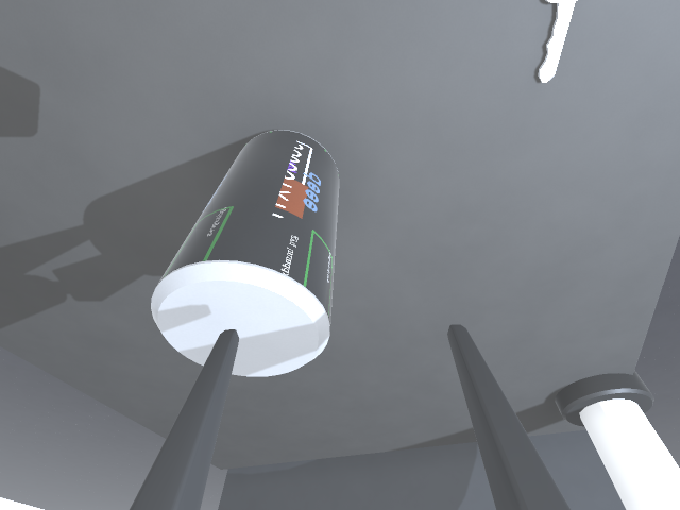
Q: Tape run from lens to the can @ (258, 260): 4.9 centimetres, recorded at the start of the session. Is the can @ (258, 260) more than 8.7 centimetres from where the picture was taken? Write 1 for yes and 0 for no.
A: 0
